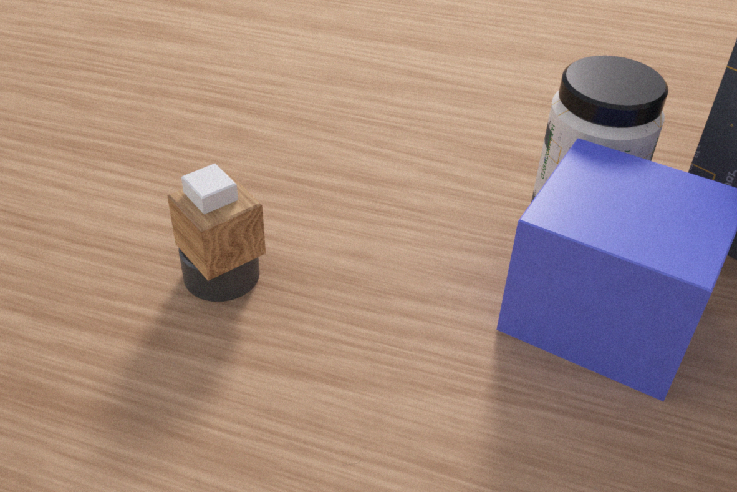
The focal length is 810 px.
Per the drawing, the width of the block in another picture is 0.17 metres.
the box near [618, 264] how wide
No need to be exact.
0.09 metres.
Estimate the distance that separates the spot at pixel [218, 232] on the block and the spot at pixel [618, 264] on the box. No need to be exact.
0.21 metres.
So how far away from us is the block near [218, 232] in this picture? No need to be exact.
0.44 metres.
